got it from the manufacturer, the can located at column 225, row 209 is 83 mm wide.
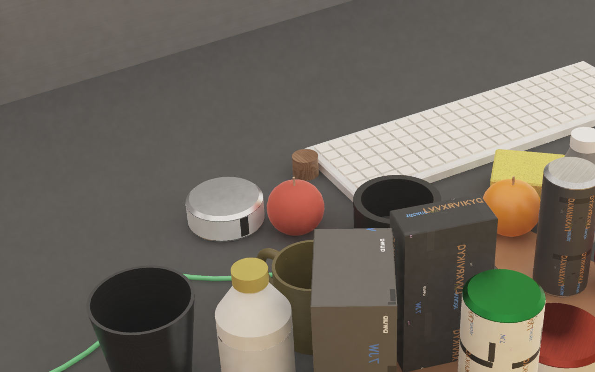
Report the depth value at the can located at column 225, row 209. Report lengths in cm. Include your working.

Physical size = 8.3 cm (as stated)
Edges: (187, 213), (263, 205)
Apparent size = √((263 − 187)² + (213 − 205)²) = 76 px
Focal length ≈ 1000 px
Depth = focal length × physical size / apparent size = 1000 × 8.3 / 76 = 109.2 cm
